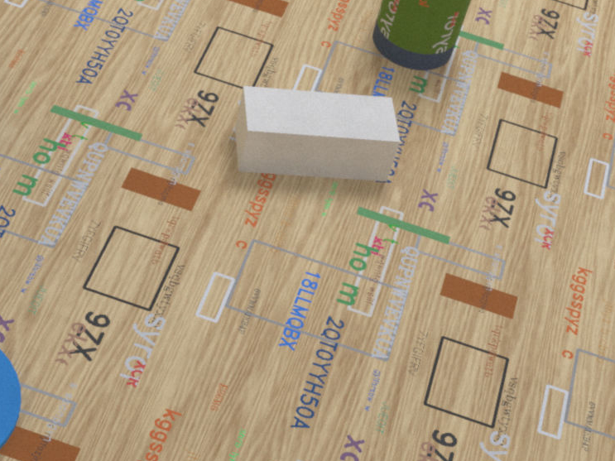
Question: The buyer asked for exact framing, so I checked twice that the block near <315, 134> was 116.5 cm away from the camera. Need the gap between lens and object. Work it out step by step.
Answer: Distance = 116.5 cm, as given
There's nothing to calculate: the depth is 116.5 cm.
